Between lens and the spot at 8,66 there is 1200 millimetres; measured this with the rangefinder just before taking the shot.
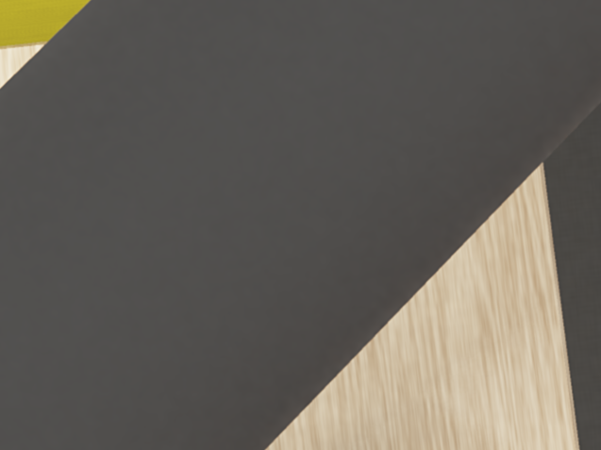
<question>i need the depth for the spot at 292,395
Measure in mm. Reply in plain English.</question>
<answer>The depth is 352 millimetres.</answer>
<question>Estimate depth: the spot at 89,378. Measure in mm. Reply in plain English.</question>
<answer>That's 324 millimetres.</answer>
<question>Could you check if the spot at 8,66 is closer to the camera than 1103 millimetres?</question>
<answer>no</answer>
